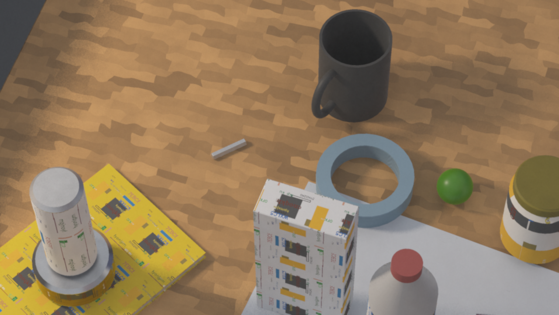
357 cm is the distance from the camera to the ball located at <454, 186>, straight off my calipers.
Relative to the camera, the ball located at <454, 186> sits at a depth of 357 cm.
